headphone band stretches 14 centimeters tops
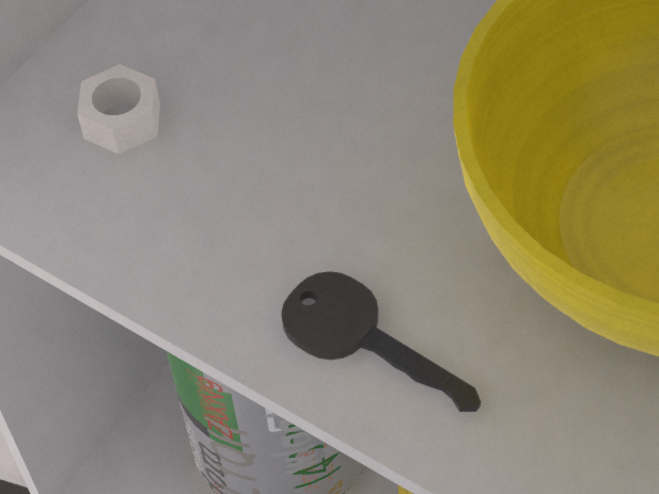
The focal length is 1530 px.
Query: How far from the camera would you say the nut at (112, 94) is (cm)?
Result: 39.9 cm
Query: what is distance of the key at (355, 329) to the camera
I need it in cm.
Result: 35.4 cm
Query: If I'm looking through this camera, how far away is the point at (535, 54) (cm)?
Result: 36.7 cm
